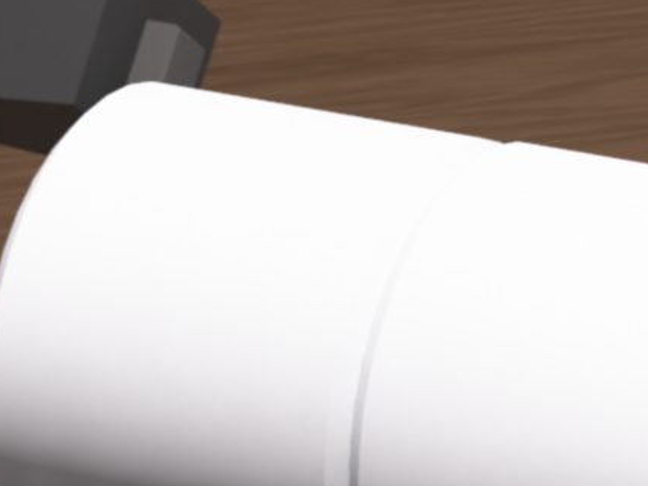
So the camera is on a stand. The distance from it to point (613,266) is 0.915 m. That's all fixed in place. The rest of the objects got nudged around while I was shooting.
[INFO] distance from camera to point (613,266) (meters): 0.915
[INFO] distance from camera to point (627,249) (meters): 0.917
